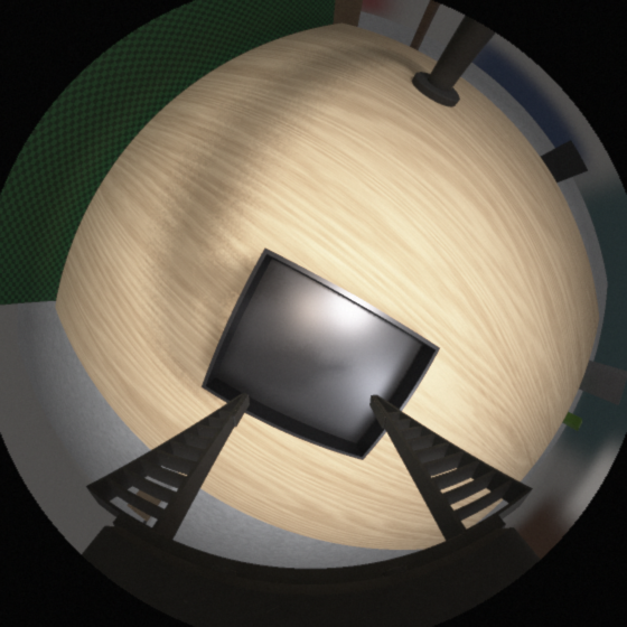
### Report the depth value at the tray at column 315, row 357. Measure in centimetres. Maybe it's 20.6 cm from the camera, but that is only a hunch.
19.8 cm

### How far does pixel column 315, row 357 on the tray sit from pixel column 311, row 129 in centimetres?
26.2 cm

